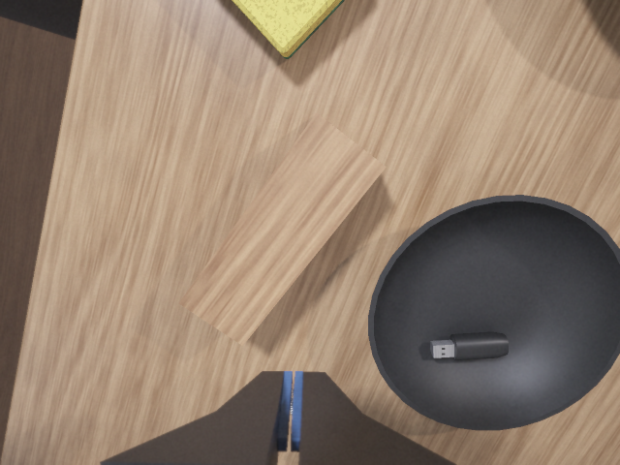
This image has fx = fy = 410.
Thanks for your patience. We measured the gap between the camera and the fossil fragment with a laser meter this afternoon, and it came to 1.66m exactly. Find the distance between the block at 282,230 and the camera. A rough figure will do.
The block at 282,230 is at a depth of 0.19m.

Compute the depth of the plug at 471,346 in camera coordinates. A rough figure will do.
The plug at 471,346 has a depth from the camera of 0.23m.

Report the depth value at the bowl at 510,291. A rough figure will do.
The camera sees the bowl at 510,291 at a depth of 0.24m.

